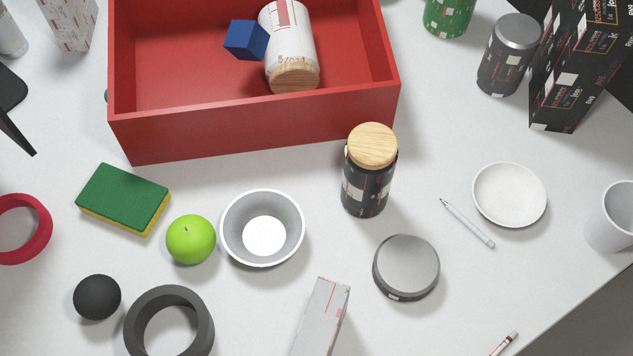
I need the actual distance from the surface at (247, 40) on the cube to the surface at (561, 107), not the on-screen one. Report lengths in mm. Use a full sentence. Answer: Between the surface at (247, 40) on the cube and the surface at (561, 107), the distance is 450 mm.
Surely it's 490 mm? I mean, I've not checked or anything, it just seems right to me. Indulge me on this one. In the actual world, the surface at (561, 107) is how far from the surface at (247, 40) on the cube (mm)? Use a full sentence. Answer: In the real scene, the surface at (247, 40) on the cube and the surface at (561, 107) are separated by 450 mm, point to point.
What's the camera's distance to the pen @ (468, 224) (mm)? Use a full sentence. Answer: The range from the camera to the pen @ (468, 224) is 821 mm.
